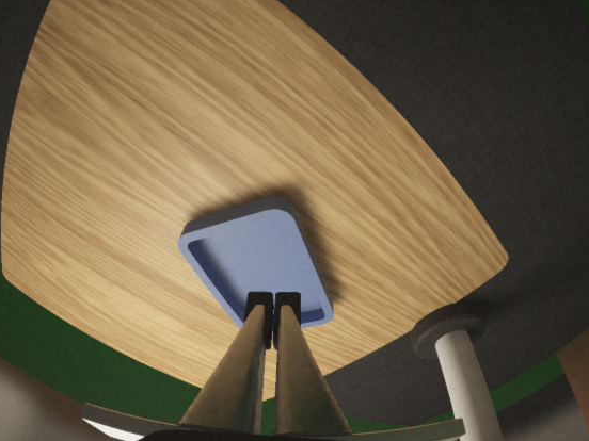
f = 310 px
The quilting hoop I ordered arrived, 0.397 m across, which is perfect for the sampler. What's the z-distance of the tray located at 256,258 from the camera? Approximately 0.241 m.
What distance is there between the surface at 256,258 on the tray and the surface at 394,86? They're about 0.161 m apart.
